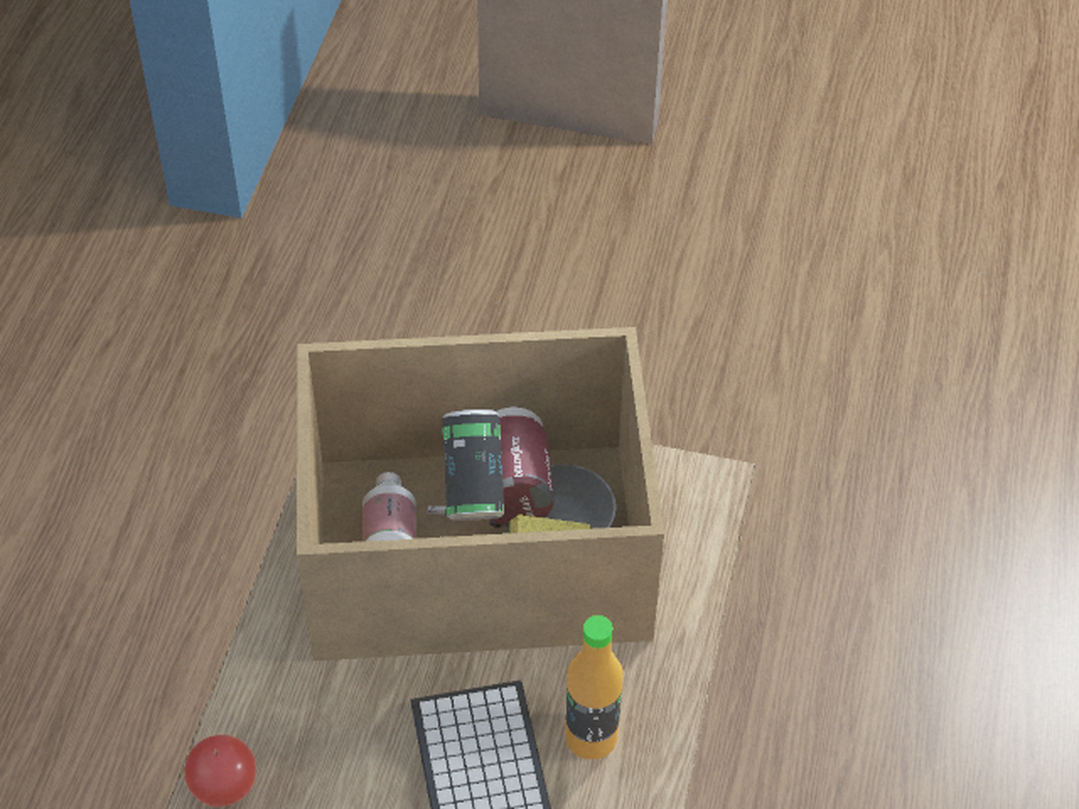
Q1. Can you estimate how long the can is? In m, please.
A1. About 0.12 meters.

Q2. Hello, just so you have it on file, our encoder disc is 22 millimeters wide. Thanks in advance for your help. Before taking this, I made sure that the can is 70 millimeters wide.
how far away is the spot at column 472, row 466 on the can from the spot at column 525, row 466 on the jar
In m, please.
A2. About 0.1 meters.

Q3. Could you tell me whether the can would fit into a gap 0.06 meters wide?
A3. Nope.

